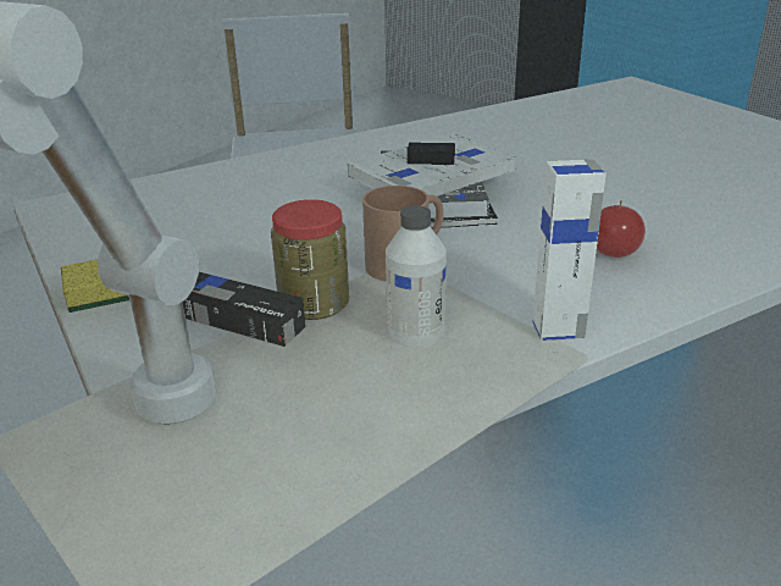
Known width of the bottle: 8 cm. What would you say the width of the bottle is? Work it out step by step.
True size ≈ 8.0 cm (your figure)
No estimate is needed, so the answer is 8.0 cm.
